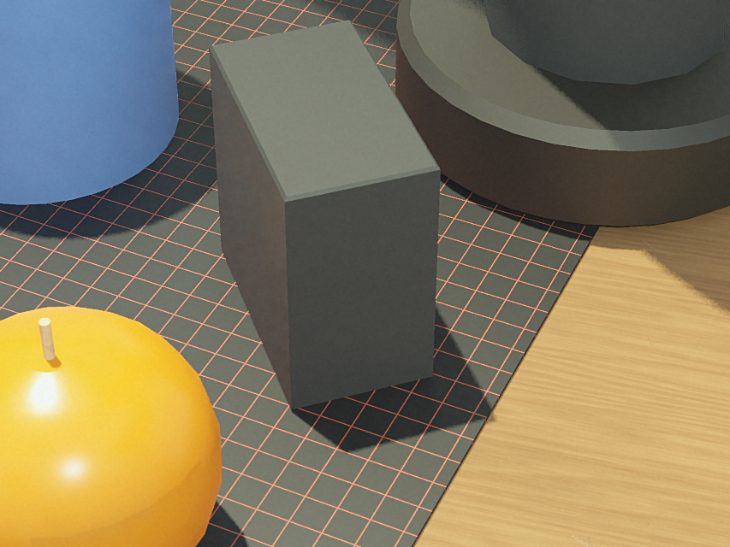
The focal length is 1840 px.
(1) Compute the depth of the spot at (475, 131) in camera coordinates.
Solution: 52.8 cm.
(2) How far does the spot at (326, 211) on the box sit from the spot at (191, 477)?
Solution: 7.6 cm.
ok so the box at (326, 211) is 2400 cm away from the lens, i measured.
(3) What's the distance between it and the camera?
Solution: About 44 cm, going by the photo. Is 2400 cm a typo?
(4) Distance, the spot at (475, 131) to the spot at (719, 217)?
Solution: 7.8 cm.
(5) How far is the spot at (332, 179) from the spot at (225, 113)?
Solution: 5.4 cm.
